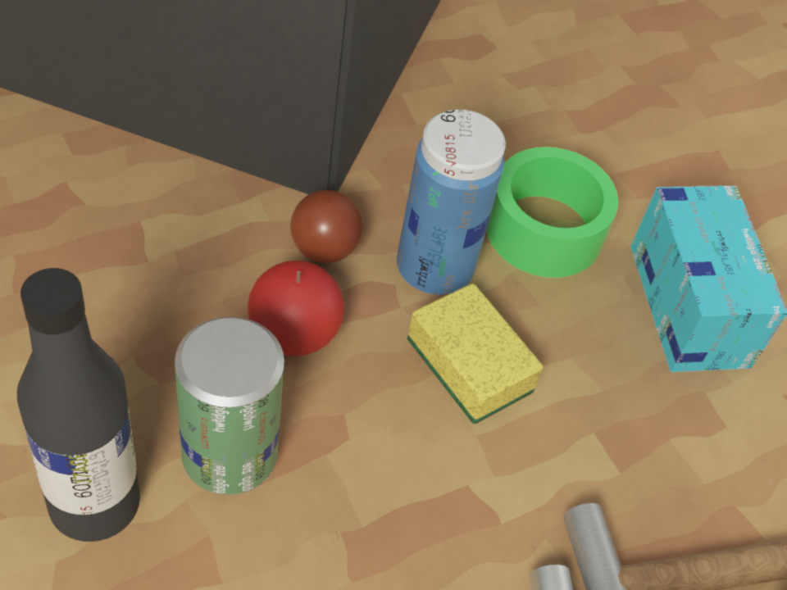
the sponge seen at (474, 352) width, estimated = 0.065 m
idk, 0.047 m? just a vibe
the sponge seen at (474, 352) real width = 0.065 m
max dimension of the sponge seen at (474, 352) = 0.094 m
